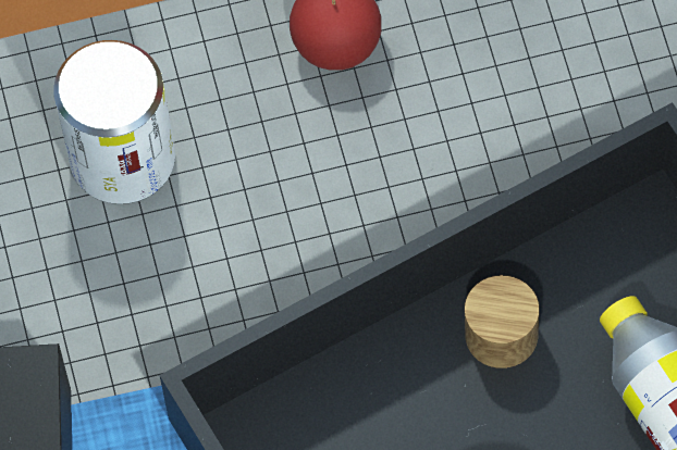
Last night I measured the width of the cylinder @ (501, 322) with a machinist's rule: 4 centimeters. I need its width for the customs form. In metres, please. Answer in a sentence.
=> The stated value is 0.04 m.
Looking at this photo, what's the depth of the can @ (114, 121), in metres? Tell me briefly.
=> Depth: 2.02 m.
